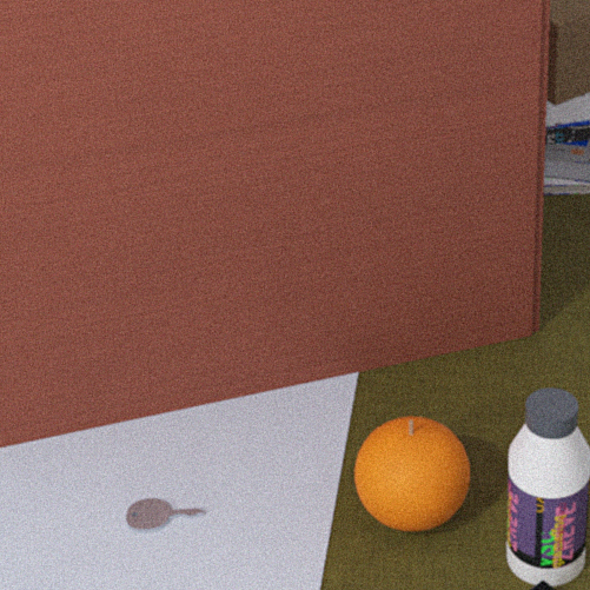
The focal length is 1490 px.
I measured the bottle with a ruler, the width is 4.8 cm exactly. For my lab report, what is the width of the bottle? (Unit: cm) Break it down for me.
Real span ~ 4.8 cm (as stated)
So the width is 4.8 cm.
